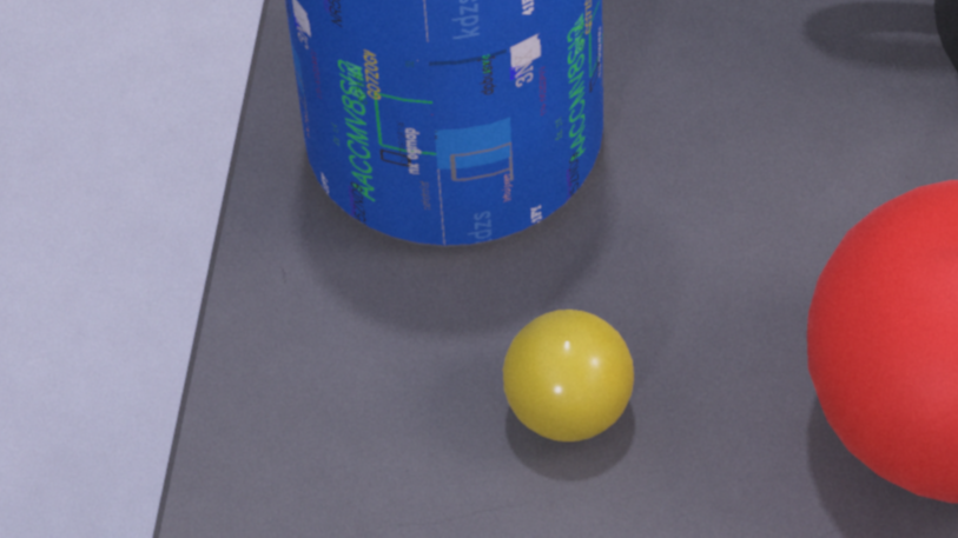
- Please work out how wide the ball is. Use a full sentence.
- For the ball, the width is 29 millimetres.
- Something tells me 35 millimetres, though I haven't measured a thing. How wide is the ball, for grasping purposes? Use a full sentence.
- Width-wise, the ball comes in at 29 millimetres.
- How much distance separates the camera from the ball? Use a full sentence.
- The z-distance from the camera to the ball is 647 millimetres.
